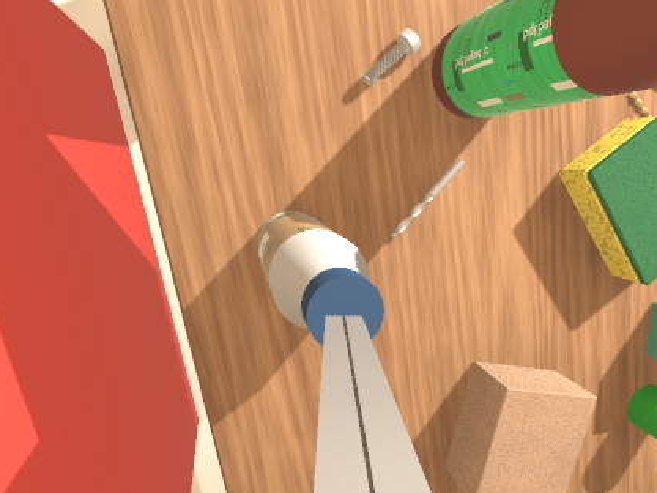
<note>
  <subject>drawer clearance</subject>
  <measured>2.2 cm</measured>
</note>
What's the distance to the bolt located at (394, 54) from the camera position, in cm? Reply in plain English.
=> Measured from the camera, the bolt located at (394, 54) is 29.2 cm away.
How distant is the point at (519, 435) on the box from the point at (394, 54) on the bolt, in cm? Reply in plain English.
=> As the crow flies, the point at (394, 54) on the bolt to the point at (519, 435) on the box is 27.8 cm.
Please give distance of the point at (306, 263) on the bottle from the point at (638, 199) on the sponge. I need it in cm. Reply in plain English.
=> The straight-line distance between the point at (306, 263) on the bottle and the point at (638, 199) on the sponge is 26.9 cm.
